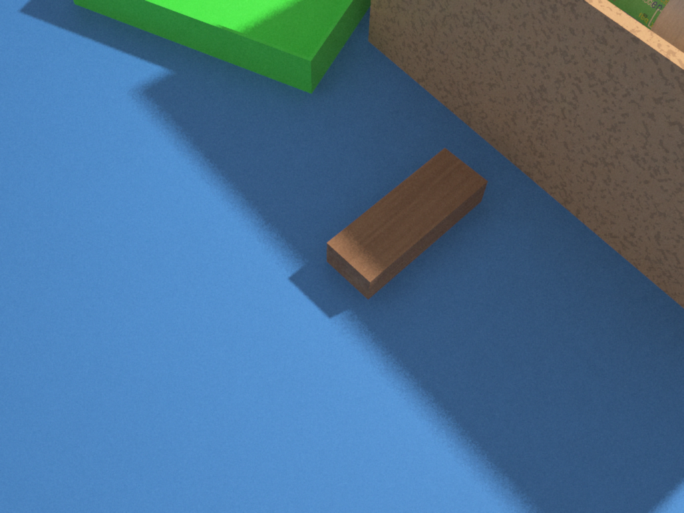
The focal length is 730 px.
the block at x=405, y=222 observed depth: 375 mm
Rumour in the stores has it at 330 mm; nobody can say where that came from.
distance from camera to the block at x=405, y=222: 375 mm
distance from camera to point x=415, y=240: 370 mm
